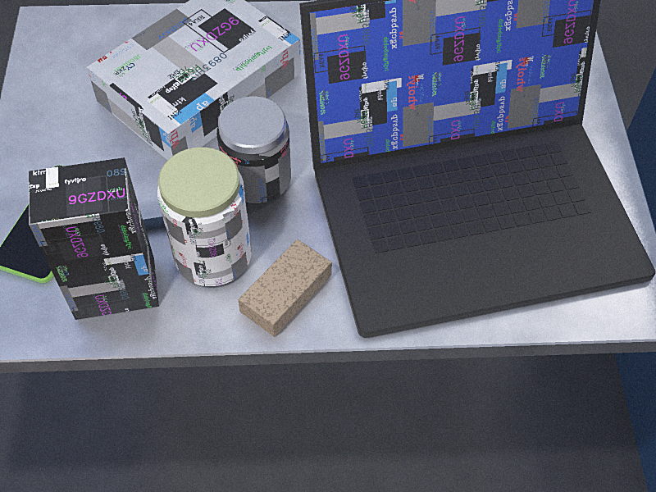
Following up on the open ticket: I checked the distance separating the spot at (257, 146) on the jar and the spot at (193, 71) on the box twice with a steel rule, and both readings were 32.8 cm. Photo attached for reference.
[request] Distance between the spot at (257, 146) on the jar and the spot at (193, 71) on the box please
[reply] 32.8 cm
